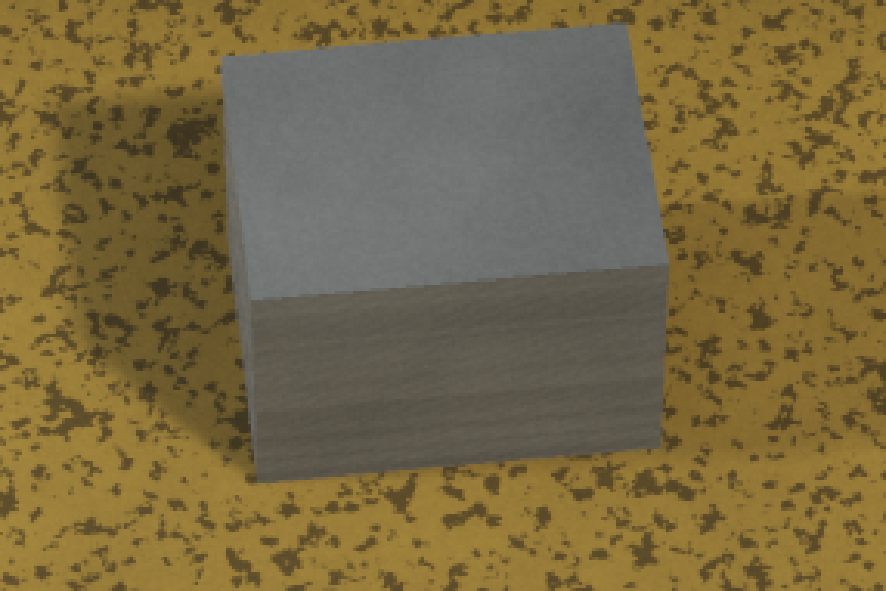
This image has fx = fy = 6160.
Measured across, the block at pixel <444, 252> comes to 0.046 m.
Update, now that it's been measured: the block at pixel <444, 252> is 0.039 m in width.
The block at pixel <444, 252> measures 0.039 m across.
